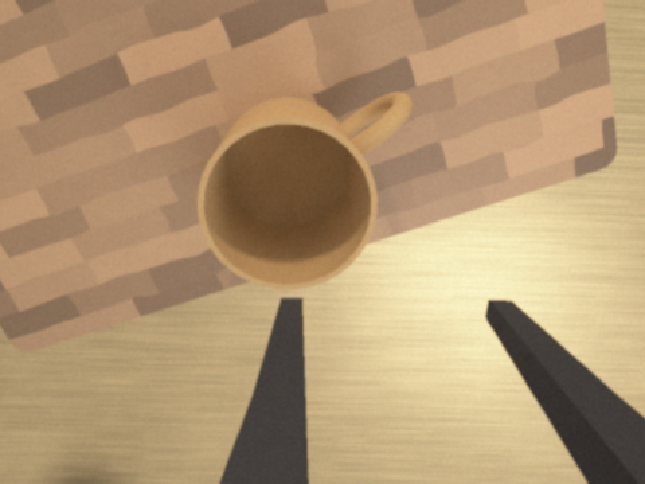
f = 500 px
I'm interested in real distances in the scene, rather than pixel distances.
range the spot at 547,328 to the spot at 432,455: 143 millimeters
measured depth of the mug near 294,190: 325 millimeters
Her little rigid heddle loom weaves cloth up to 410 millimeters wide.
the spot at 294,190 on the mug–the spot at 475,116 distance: 123 millimeters
